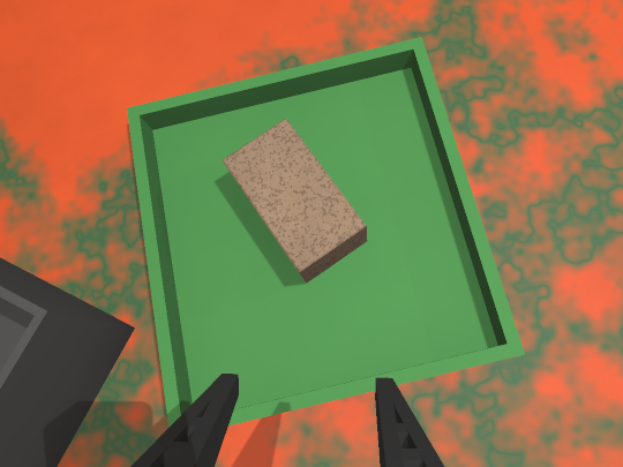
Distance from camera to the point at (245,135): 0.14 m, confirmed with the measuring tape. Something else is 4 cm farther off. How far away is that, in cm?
18 cm.
